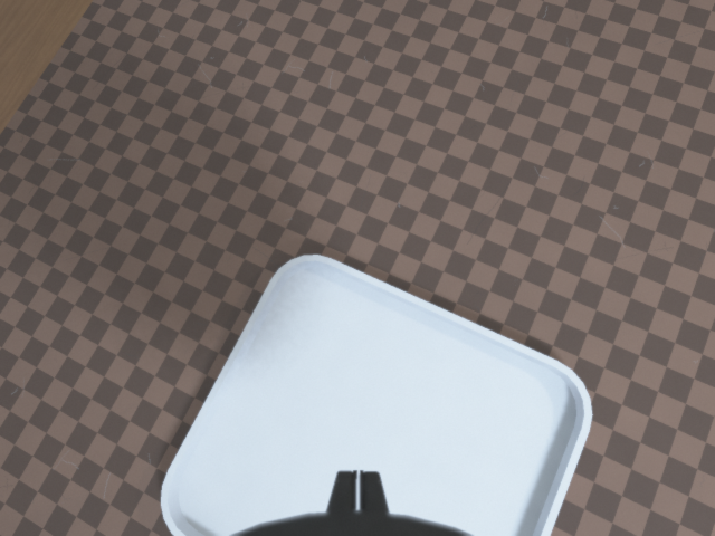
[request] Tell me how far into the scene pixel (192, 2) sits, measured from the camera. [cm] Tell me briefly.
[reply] 33.3 centimeters from the camera.
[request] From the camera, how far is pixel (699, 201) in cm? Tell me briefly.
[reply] I'd estimate 26.2 centimeters.
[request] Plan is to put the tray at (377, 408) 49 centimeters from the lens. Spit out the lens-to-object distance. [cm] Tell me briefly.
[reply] Looks like 24.9 centimeters.
